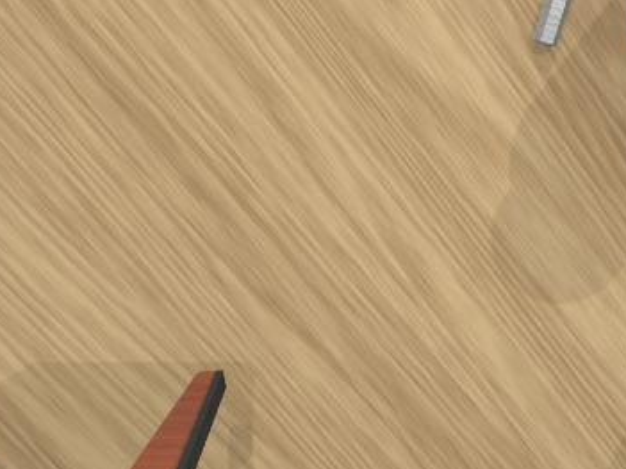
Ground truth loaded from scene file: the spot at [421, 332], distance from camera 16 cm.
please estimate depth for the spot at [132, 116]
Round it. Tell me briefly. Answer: The depth is 16 cm.
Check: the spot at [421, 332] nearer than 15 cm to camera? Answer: no
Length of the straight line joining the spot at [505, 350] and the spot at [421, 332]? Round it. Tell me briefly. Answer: Straight line: 2 cm.
